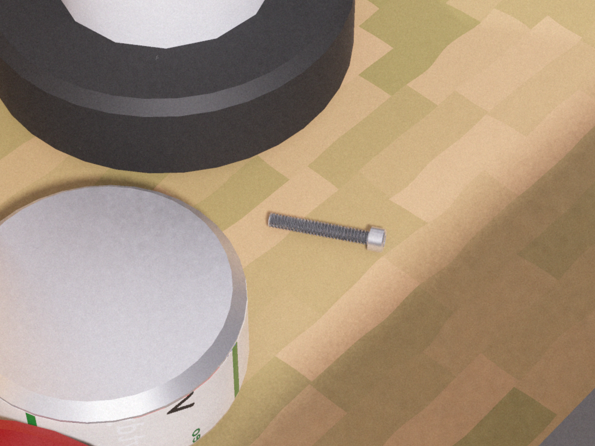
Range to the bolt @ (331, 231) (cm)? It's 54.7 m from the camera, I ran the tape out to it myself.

That 54.7 m doesn't fit this picture. I'd estimate 54.7 cm.

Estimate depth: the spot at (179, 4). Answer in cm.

Roughly 54.3 cm.

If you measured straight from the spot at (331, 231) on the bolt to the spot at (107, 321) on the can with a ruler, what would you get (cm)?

I'd say 9.1 cm.

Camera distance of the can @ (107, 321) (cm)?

The camera is 48.7 cm from the can @ (107, 321).

